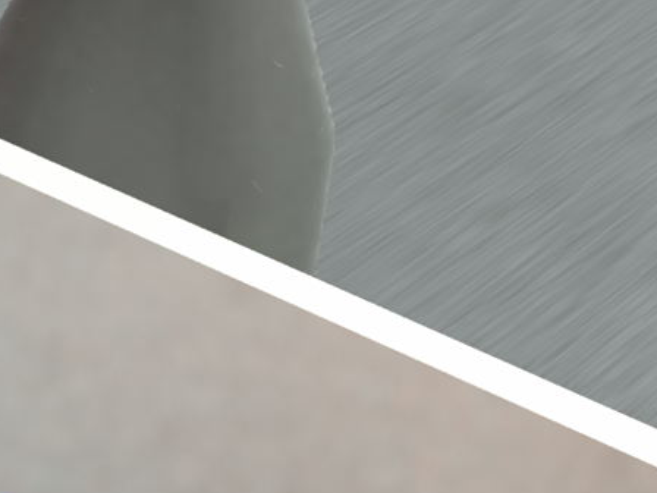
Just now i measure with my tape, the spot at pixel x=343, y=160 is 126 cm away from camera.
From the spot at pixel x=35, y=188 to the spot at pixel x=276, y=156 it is 11 cm.
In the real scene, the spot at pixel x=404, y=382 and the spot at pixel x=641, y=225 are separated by 56 cm, point to point.
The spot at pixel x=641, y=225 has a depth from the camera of 125 cm.
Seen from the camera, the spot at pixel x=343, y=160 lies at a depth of 126 cm.
